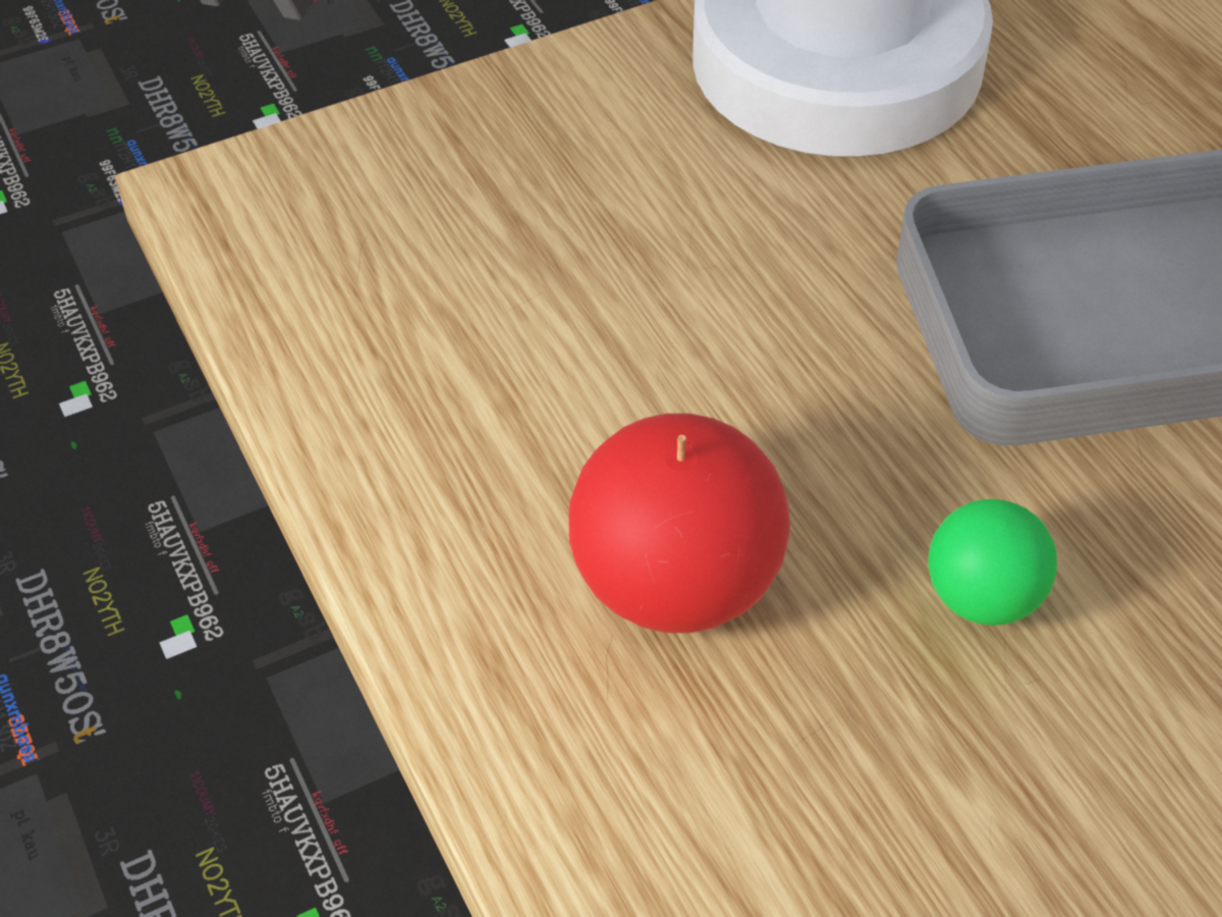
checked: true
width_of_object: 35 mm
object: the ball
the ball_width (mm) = 35
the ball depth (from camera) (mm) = 484
